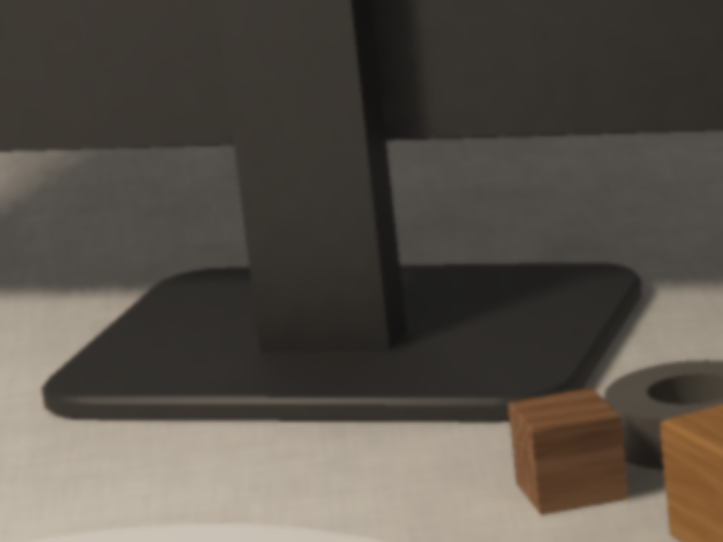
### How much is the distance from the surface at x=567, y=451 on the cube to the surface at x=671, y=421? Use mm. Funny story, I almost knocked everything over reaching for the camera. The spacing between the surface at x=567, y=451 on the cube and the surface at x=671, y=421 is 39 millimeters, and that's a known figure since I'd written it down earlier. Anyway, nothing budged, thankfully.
39 millimeters.

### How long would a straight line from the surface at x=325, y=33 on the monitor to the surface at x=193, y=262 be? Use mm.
About 183 millimeters.

